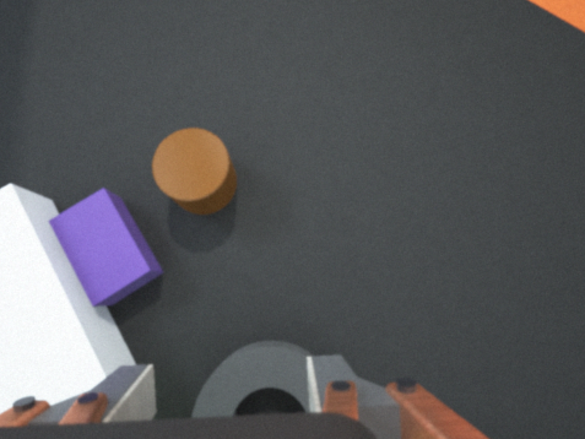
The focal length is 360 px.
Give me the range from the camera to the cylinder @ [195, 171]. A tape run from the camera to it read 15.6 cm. That's given as 15.6 cm.
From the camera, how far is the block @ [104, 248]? The camera is 15.9 cm from the block @ [104, 248].
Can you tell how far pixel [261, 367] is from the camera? 15 cm.
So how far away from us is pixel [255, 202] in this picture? The camera is 18.3 cm from pixel [255, 202].
